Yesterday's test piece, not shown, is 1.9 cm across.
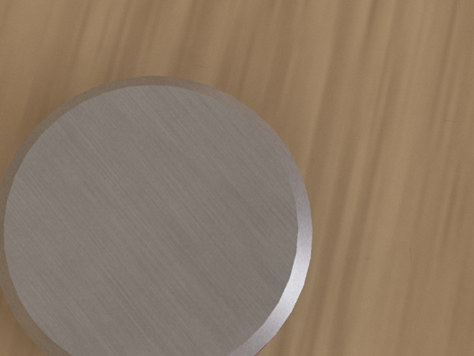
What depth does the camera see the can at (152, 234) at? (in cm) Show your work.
Actual span: about 8.4 cm
Opposite edges: (39, 347), (265, 121)
Span in the image = sqrt((265 - 39)^2 + (347 - 121)^2) = 320 px
Focal length: about 920 px
Distance from the camera = focal length * actual span / span in the image = 920 * 8.4 / 320 = 24.1 cm
